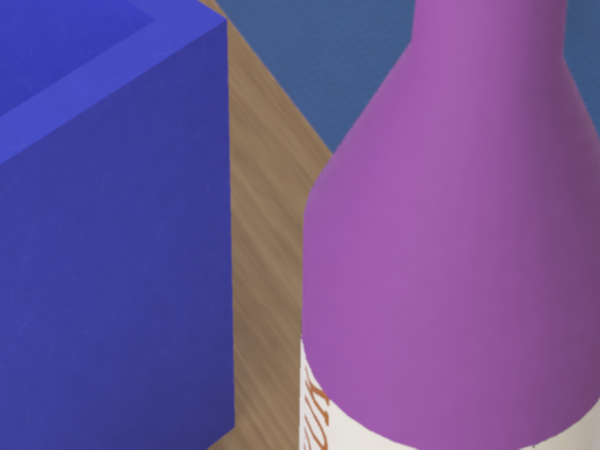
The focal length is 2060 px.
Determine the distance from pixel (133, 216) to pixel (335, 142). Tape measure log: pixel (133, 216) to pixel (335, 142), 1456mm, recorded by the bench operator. 1456mm
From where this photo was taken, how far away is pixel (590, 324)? 510mm
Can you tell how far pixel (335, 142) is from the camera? 2086mm
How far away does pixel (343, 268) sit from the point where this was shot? 510mm
